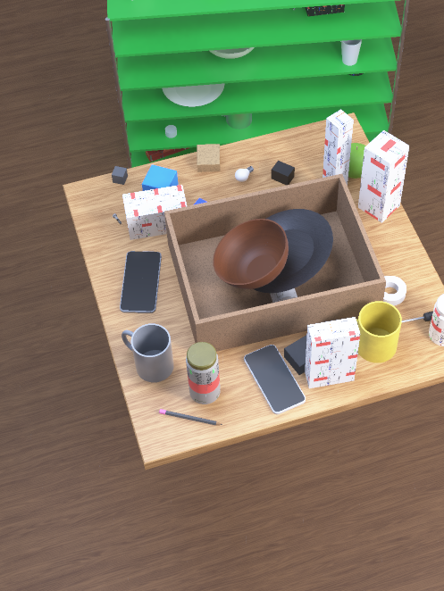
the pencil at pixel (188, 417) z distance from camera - 2.2 metres
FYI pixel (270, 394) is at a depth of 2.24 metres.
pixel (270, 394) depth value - 2.24 metres
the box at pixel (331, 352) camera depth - 2.15 metres
